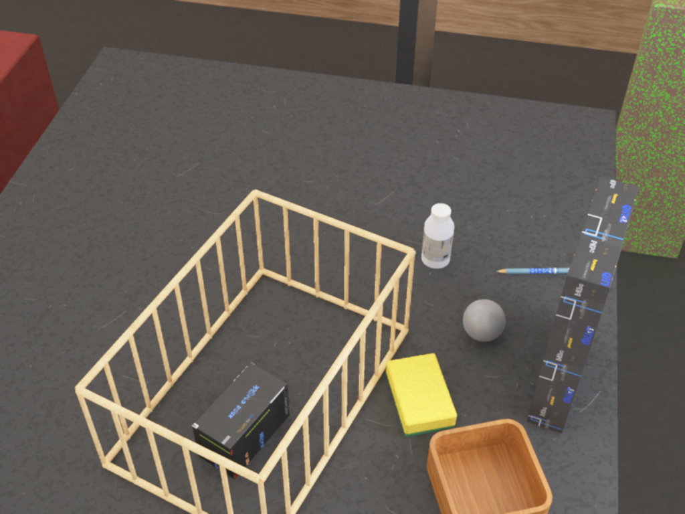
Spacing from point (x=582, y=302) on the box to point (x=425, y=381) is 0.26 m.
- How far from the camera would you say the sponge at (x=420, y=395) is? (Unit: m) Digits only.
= 1.107
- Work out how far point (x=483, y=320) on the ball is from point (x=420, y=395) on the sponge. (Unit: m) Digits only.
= 0.136
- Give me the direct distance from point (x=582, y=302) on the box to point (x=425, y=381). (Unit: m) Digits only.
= 0.26
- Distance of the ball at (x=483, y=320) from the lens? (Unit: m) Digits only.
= 1.161
